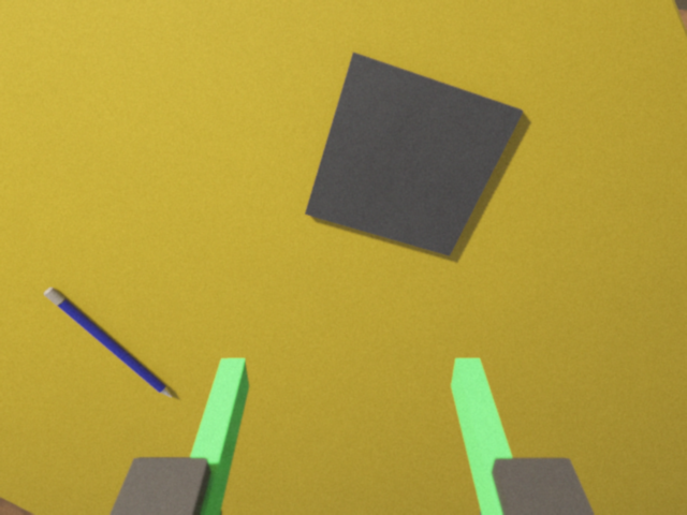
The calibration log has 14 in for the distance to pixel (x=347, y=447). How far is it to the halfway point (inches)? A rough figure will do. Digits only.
7
